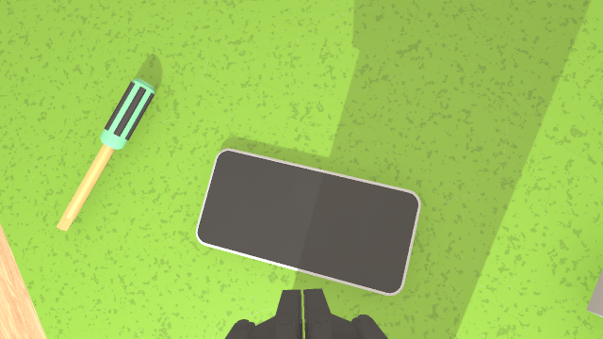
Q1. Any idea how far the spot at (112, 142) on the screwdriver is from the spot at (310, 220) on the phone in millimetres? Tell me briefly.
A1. 153 mm

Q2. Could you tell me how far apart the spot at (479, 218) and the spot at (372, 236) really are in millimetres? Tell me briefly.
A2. About 72 mm apart.

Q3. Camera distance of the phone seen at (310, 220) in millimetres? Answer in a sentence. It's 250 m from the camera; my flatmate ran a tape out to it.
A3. That 250 m doesn't fit this picture. I'd estimate 250 mm.

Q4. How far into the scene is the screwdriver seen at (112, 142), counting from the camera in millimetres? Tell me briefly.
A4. Somewhere near 265 mm.

